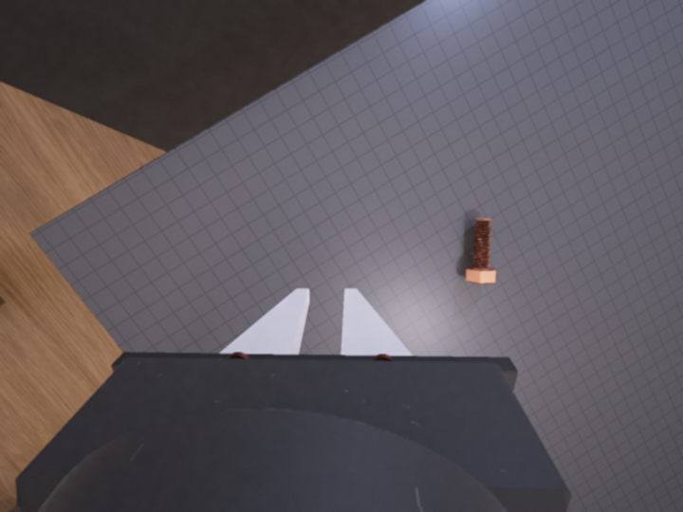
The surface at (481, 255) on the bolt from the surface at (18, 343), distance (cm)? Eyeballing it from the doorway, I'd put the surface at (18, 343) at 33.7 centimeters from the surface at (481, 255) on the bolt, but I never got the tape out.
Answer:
Looks like 147.5 centimeters.
